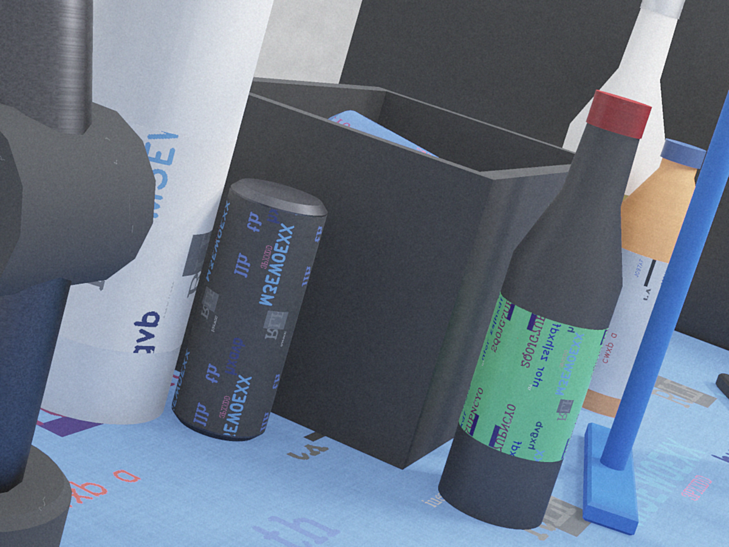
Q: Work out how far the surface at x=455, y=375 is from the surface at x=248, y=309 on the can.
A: Around 5.8 in.
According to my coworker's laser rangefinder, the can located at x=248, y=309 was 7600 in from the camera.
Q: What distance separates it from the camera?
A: It looks closer to 27.4 in, so I'd double-check that 7600 in.
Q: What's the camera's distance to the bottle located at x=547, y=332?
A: Roughly 27.1 in.
